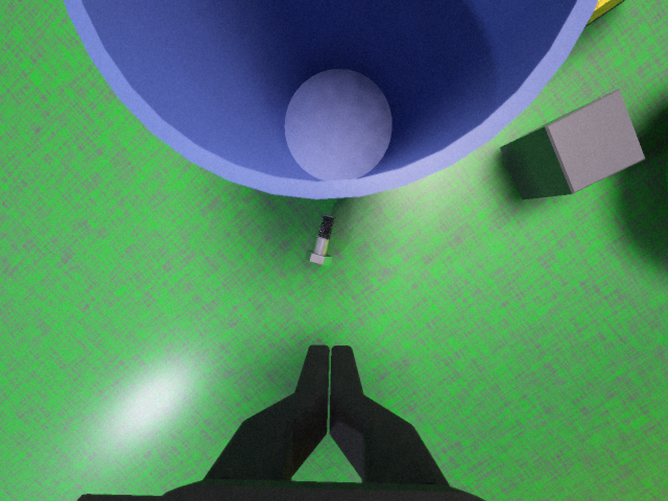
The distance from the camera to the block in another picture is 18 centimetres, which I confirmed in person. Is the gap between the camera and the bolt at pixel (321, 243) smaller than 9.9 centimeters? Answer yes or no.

no

